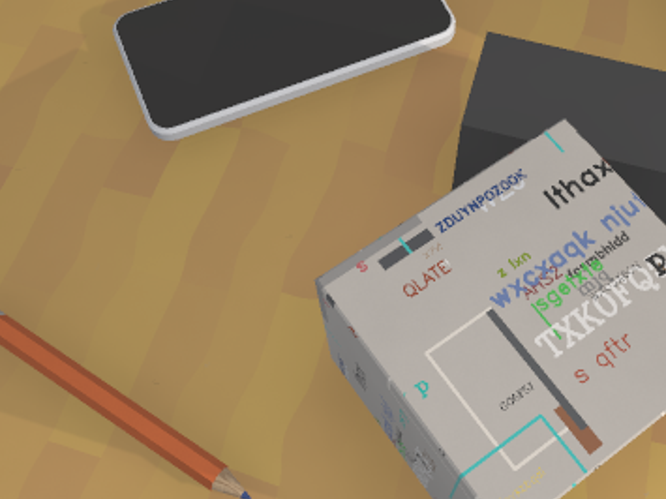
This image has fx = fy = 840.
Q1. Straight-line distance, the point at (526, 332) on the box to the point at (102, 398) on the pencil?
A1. 16 centimeters

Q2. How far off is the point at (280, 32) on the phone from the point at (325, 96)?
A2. 4 centimeters

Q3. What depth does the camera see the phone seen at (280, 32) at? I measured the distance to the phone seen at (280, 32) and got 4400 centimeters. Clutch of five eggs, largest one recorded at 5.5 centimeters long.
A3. I think there's been a mix-up: it looks like 37 centimeters, not 4400 centimeters.

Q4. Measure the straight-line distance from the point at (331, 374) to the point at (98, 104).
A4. 16 centimeters

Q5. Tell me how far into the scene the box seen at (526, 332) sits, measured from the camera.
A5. 23 centimeters

